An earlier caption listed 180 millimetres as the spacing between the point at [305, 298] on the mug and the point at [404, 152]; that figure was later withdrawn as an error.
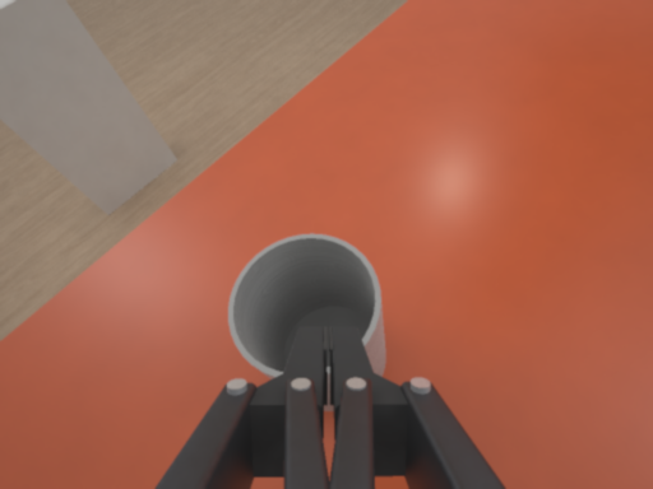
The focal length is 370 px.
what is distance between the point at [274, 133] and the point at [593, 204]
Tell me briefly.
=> Somewhere around 336 millimetres.
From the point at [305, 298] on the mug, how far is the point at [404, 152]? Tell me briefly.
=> Close to 203 millimetres.
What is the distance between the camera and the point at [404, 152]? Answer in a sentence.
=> It's about 395 millimetres away.
